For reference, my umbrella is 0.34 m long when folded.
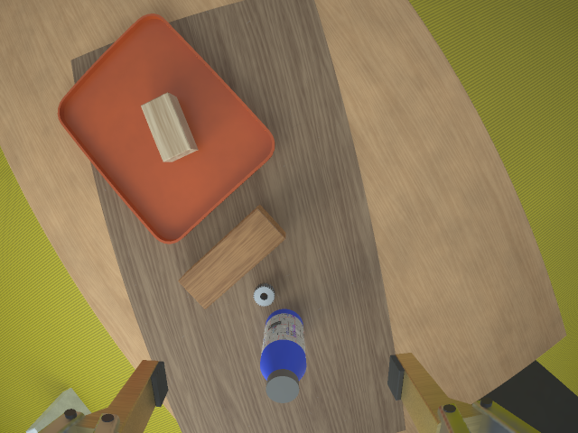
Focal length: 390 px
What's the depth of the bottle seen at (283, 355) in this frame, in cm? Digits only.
36
